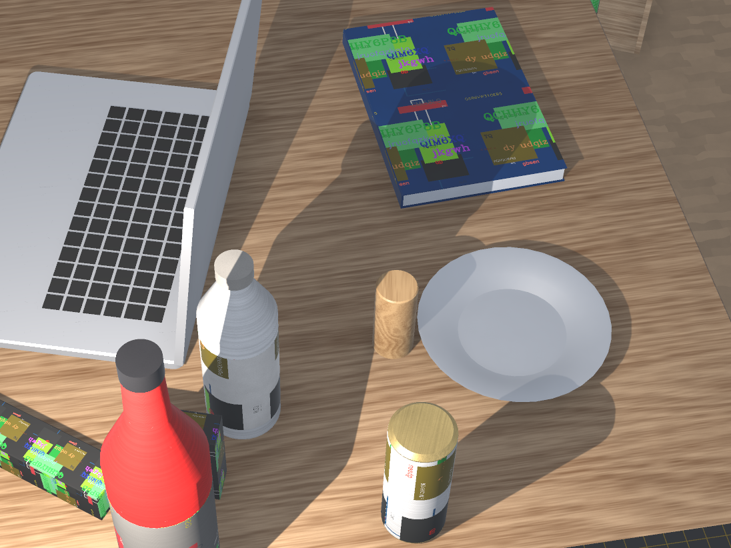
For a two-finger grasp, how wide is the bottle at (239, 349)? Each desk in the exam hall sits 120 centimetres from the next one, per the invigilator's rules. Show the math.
Distance ≈ 111.2 cm
Edges: (199, 348), (278, 340)
Apparent span = √((278 − 199)² + (348 − 340)²) = 79 px
Focal length ≈ 1400 px
Physical span = distance × apparent span ÷ focal length = 111.2 × 79 ÷ 1400 = 6.3 cm
